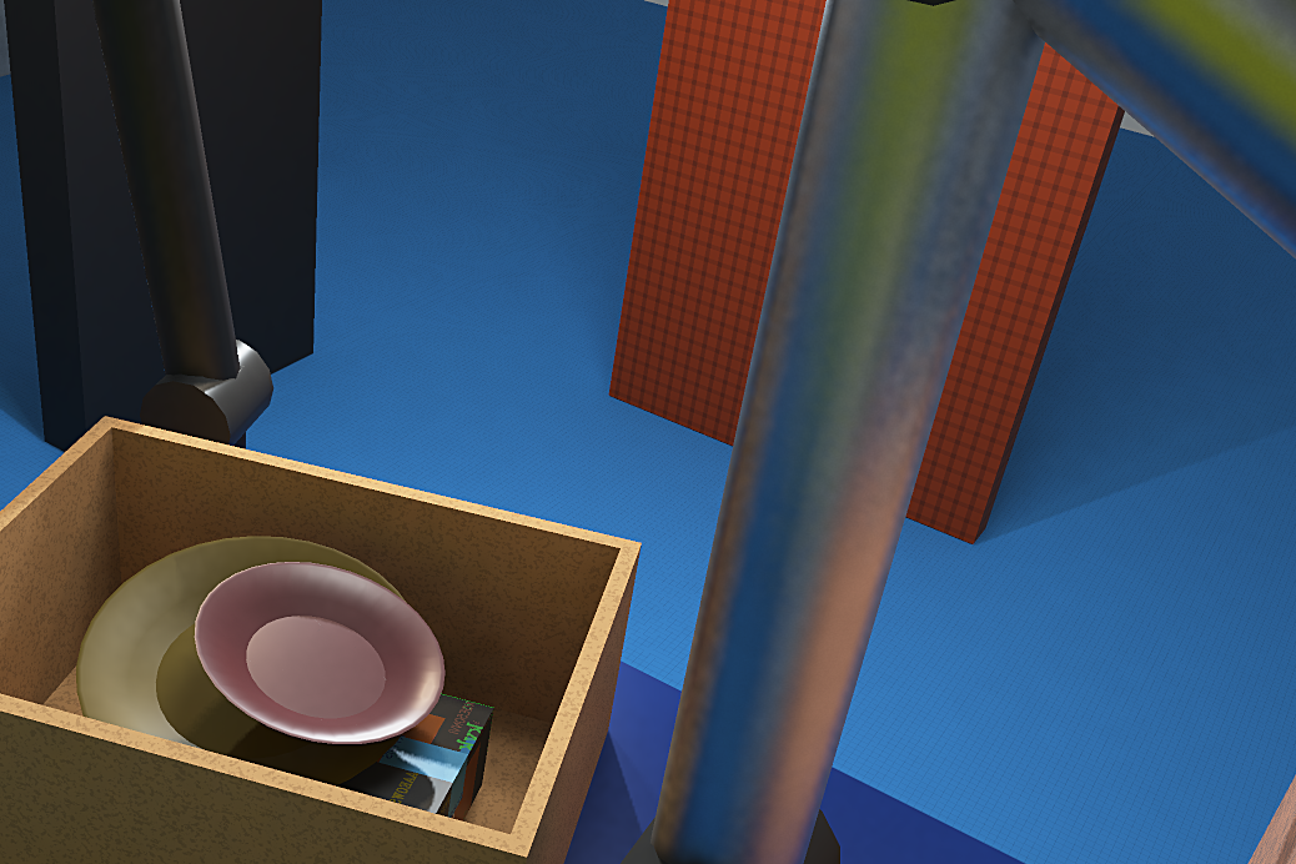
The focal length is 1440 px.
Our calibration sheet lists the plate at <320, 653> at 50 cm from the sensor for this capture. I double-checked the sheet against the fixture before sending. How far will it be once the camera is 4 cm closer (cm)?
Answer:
That would be 46 cm.
